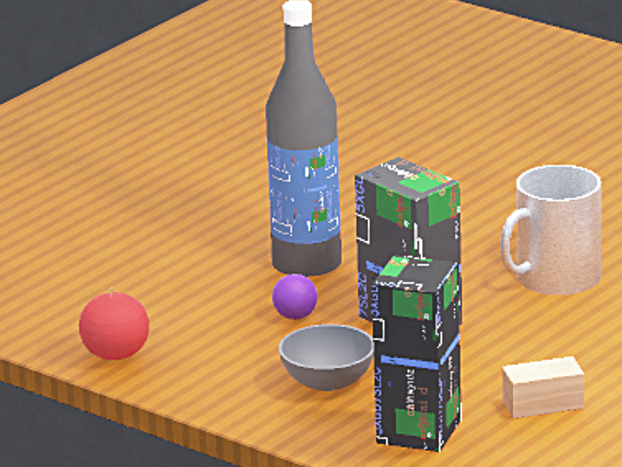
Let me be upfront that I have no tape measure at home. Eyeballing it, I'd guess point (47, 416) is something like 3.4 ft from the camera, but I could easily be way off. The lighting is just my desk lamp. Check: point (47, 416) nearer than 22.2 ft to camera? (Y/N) Y
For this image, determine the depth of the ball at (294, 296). 13.9 ft
